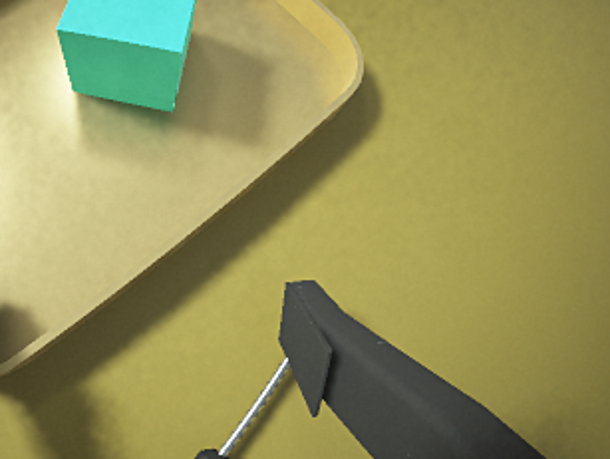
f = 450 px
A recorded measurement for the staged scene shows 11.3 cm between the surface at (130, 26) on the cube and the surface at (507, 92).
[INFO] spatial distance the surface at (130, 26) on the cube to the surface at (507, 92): 11.3 cm
